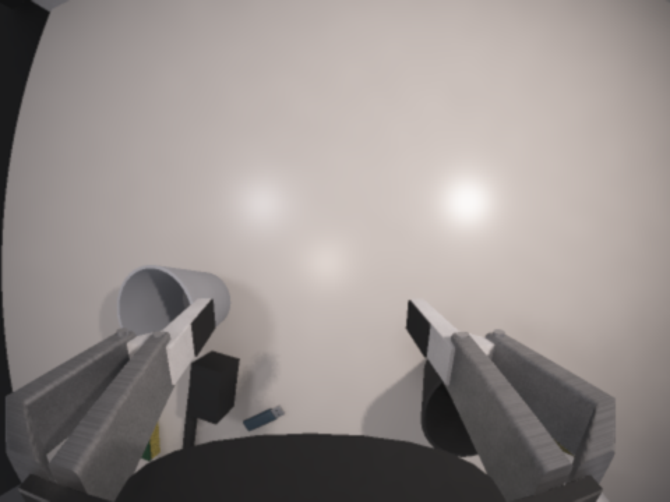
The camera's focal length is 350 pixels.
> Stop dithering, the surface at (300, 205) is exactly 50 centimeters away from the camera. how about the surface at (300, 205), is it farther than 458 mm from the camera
Yes.
